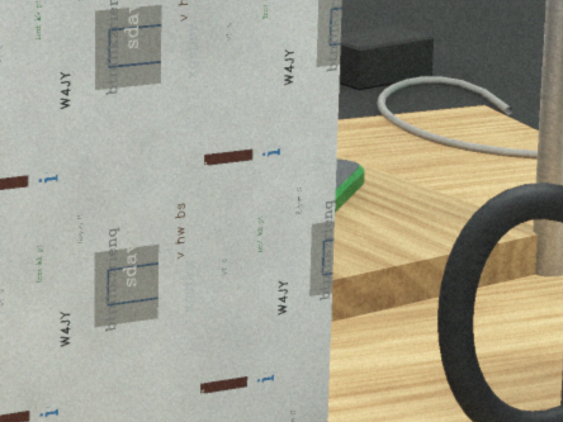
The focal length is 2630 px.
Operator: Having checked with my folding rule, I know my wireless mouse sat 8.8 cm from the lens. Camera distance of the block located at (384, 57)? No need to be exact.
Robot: 120 cm
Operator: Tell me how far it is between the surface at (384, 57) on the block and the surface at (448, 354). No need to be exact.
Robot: 50 cm
